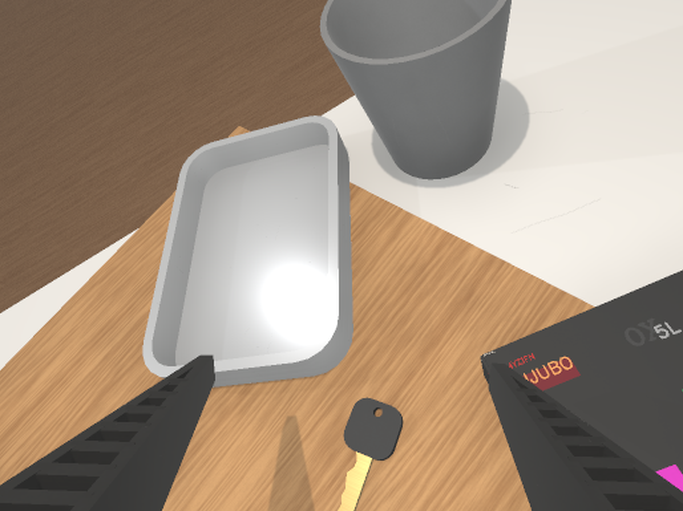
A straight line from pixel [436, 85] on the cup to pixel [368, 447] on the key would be 15.2 centimetres long.
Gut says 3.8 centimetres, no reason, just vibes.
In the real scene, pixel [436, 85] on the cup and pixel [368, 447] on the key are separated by 15.2 centimetres, point to point.
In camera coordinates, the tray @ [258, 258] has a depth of 26.1 centimetres.
